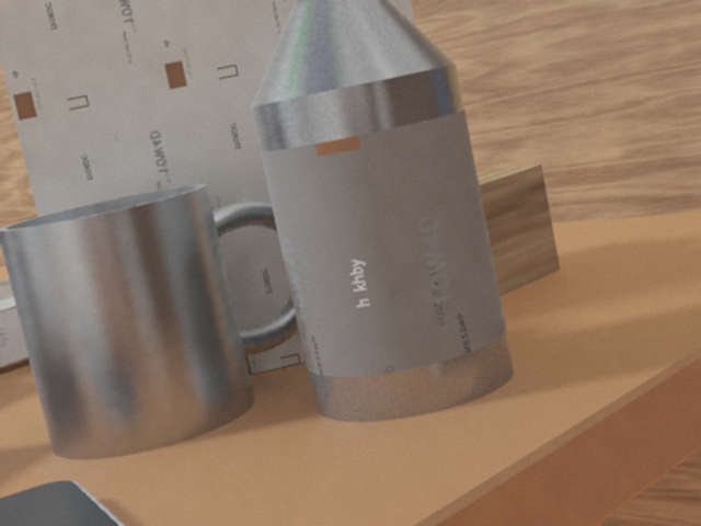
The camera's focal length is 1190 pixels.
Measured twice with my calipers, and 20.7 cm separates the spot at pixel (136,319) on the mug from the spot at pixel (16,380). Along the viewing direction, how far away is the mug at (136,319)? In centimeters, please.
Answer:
40.2
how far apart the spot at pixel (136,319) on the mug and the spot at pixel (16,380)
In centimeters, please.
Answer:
20.7
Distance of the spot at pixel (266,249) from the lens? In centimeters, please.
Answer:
48.2
